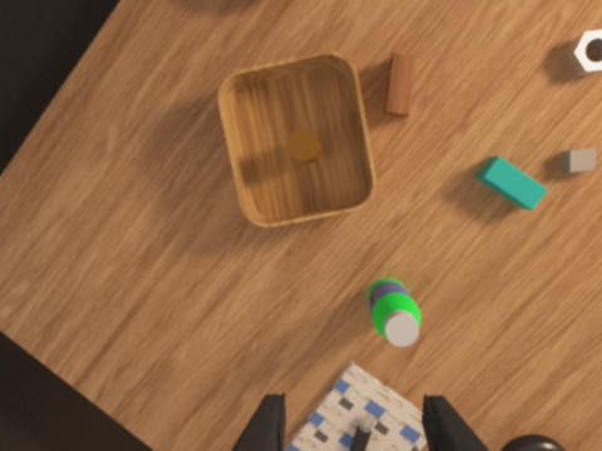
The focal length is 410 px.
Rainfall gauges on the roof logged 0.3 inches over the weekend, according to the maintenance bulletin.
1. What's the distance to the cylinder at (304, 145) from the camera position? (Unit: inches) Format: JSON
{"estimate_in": 15.9}
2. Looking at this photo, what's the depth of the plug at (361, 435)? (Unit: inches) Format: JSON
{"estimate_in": 18.6}
